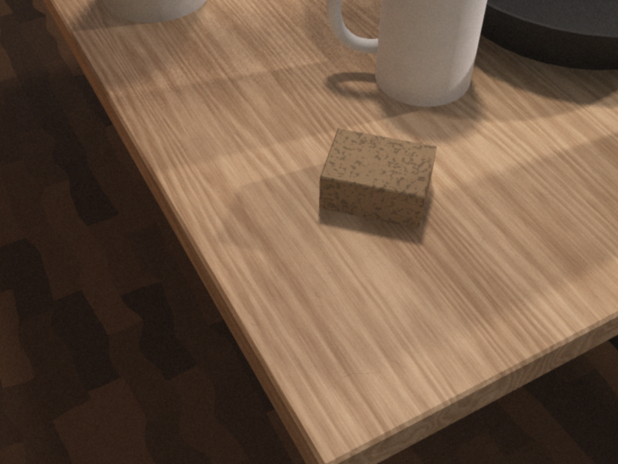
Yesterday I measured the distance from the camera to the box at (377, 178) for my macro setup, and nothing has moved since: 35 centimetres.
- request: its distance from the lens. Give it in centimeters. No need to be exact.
35 centimetres

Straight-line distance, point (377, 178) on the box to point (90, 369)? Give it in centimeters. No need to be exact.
About 72 centimetres

